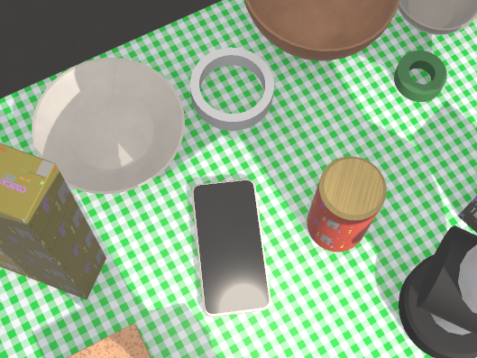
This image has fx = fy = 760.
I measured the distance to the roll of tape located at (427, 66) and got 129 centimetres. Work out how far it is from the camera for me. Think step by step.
Depth = 129.0 cm (from the question)
There's nothing to calculate: the depth is 129.0 cm.
